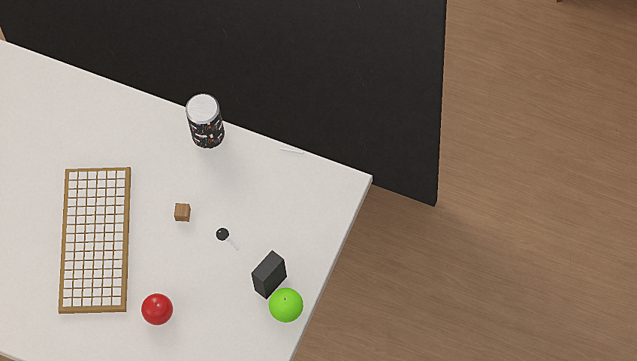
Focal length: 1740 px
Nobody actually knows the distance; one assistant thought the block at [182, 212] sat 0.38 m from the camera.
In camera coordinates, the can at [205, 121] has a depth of 3.37 m.
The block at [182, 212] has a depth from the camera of 3.4 m.
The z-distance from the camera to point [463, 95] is 4.53 m.
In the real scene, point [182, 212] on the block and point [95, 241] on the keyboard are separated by 0.18 m, point to point.
